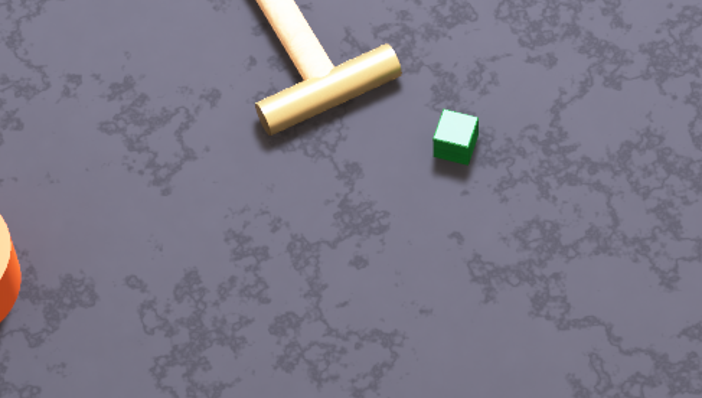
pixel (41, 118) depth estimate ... 6.4 ft
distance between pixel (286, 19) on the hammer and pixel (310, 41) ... 0.1 ft
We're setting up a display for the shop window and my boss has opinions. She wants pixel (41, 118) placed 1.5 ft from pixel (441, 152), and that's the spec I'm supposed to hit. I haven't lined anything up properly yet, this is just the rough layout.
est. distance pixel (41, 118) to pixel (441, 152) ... 1 ft
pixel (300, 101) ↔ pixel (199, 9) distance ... 0.4 ft
